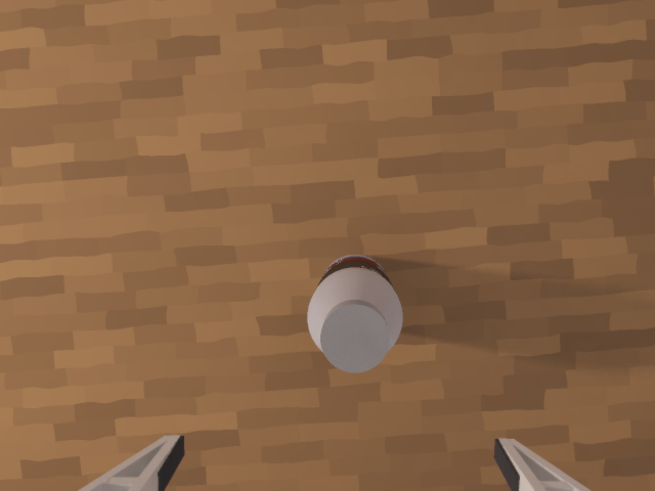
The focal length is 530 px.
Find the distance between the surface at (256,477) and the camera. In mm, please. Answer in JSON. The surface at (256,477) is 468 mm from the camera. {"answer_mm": 468}
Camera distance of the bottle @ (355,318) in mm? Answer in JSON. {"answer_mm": 273}
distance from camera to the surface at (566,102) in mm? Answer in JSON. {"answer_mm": 434}
